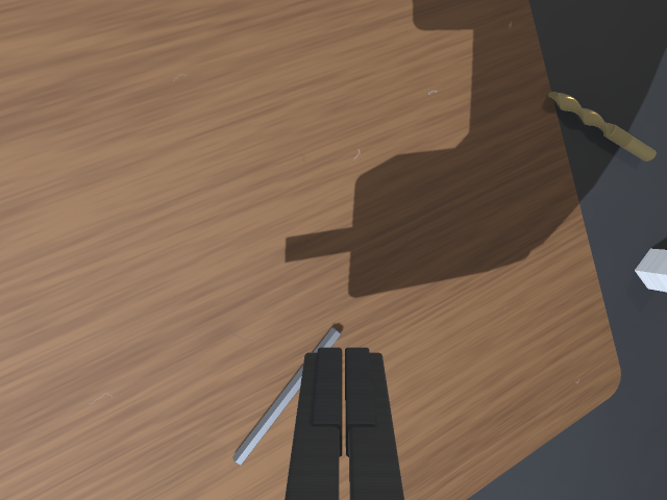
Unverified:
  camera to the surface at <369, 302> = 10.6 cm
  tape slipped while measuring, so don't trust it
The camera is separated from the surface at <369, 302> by 20.3 cm.
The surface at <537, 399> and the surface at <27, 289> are 29 cm apart.
